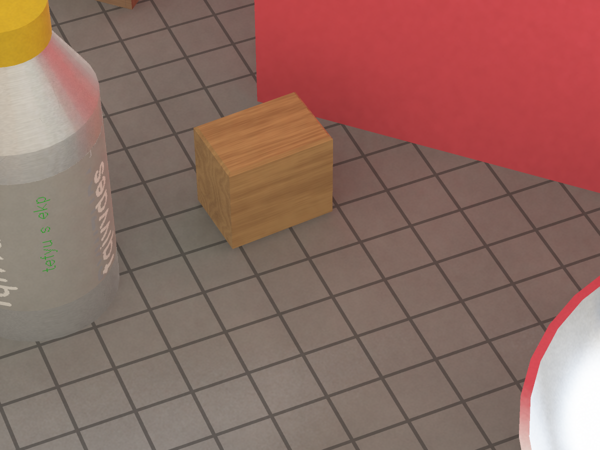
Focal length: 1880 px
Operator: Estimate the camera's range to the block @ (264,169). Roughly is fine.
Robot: 63 centimetres
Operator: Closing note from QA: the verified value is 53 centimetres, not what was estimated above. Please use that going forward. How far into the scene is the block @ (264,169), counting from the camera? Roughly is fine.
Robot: 53 centimetres
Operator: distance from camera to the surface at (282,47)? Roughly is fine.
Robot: 57 centimetres
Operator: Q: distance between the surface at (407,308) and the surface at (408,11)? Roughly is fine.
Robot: 9 centimetres
